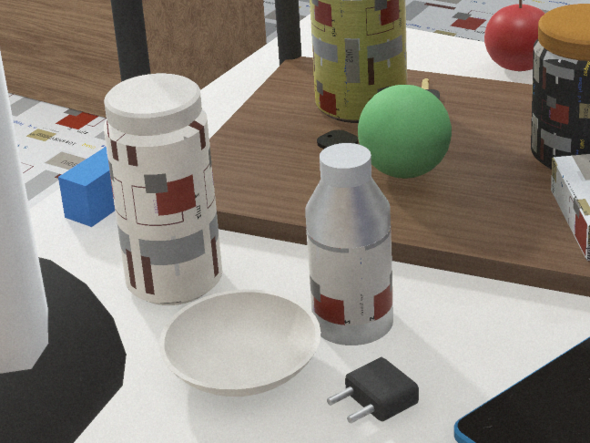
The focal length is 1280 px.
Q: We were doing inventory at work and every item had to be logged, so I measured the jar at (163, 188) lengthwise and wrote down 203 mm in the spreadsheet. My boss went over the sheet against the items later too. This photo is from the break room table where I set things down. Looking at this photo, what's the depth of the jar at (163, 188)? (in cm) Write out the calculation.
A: Real size ≈ 20.3 cm (given)
Opposite edges: (150, 74), (174, 305)
Size in pixels = sqrt((174 - 150)^2 + (305 - 74)^2) = 232 px
Depth = focal length * real size / size in pixels = 1280 * 20.3 / 232 = 112.0 cm
